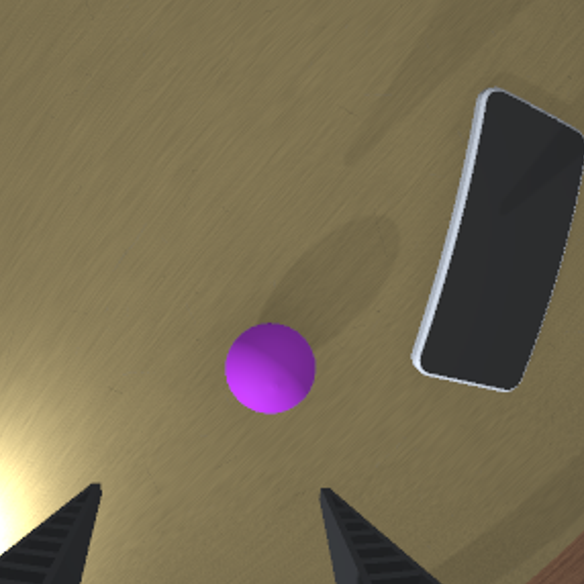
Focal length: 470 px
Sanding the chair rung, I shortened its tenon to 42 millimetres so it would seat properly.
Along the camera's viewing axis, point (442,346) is 229 millimetres out.
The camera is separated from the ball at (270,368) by 187 millimetres.
